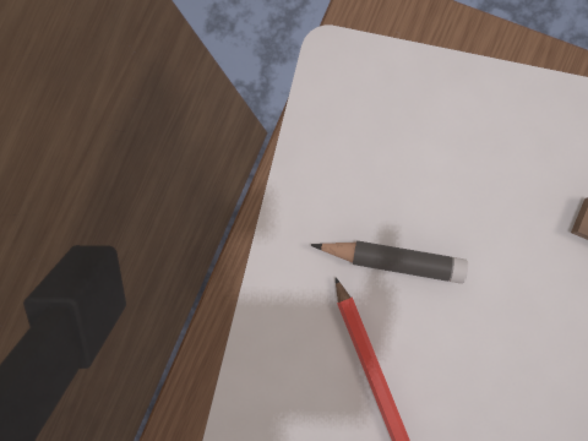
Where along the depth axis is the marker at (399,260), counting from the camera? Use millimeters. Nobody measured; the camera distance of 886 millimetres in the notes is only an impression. Close to 320 millimetres.
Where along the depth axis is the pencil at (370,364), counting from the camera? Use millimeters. About 323 millimetres from the camera.
